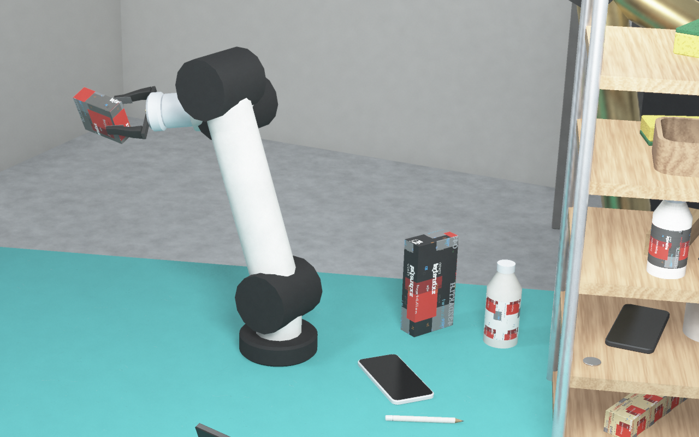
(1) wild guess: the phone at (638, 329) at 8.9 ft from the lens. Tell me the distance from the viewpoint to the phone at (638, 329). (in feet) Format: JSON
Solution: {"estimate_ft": 6.2}
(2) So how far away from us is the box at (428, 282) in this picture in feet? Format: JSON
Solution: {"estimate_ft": 7.2}
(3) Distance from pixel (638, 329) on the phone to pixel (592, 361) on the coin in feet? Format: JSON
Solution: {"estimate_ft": 0.4}
